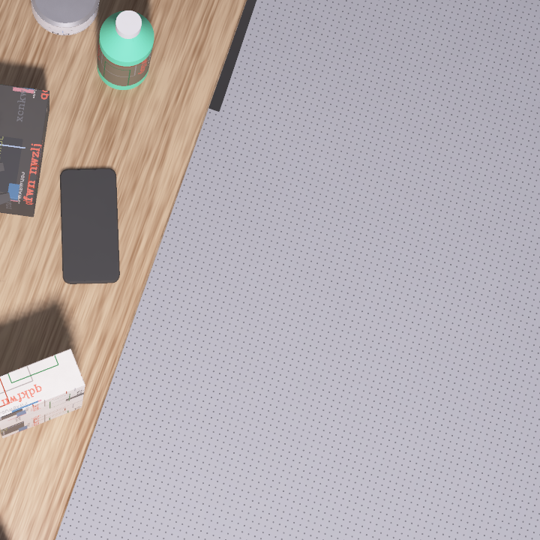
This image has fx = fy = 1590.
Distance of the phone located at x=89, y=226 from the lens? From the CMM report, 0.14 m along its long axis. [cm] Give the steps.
Physical size = 14.0 cm (as stated)
Edge pixels: (88, 169), (91, 283)
Size in pixels = sqrt((91 - 88)^2 + (283 - 169)^2) = 114 px
Depth = focal length * physical size / size in pixels = 1590 * 14.0 / 114 = 195.3 cm
